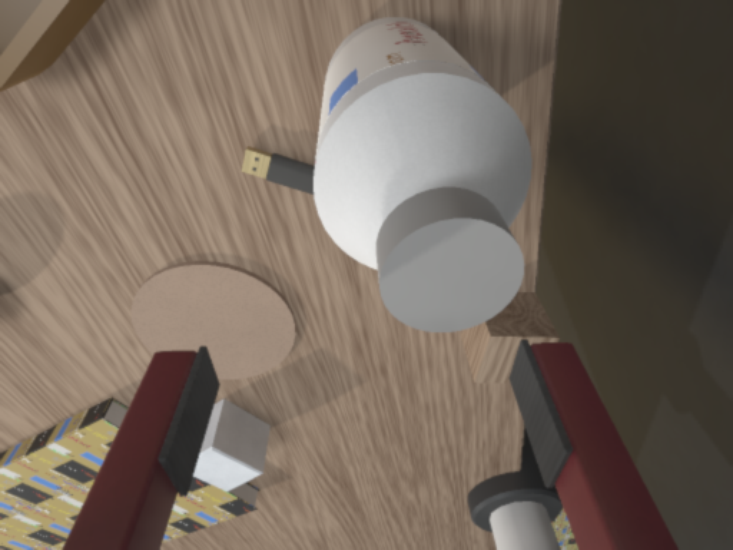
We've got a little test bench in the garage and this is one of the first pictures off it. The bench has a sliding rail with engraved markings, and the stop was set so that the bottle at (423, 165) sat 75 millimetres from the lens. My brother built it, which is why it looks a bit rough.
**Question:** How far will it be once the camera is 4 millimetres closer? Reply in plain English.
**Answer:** That would be 71 millimetres.

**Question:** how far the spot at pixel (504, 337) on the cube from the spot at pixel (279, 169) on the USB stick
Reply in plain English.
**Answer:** As the crow flies, the spot at pixel (504, 337) on the cube to the spot at pixel (279, 169) on the USB stick is 116 millimetres.

